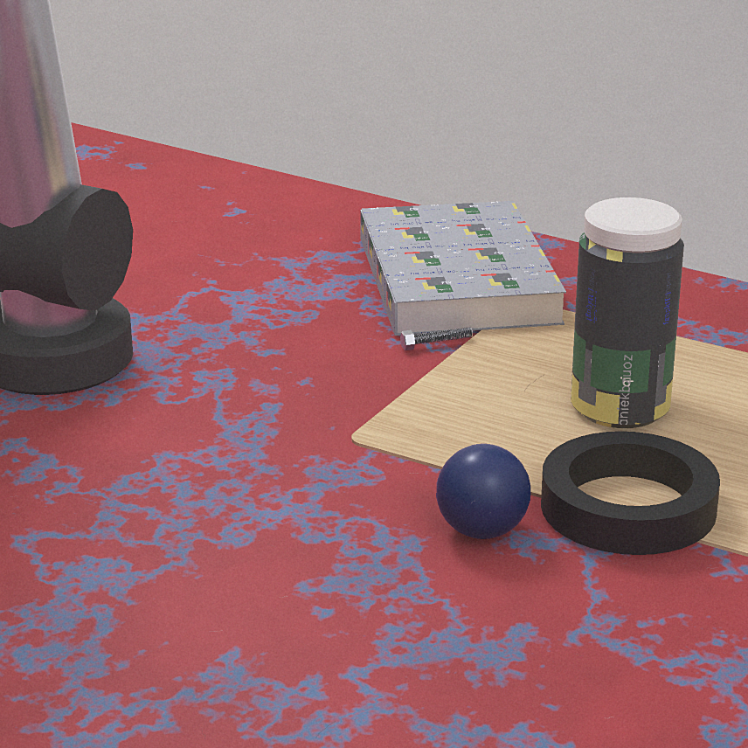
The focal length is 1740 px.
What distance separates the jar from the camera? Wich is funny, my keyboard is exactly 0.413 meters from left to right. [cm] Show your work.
True span ≈ 15.2 cm
Edges: (616, 427), (635, 197)
Apparent span = √((635 - 616)² + (427 - 197)²) = 231 px
Distance = focal length · true span / apparent span = 1740 · 15.2 / 231 = 114.5 cm
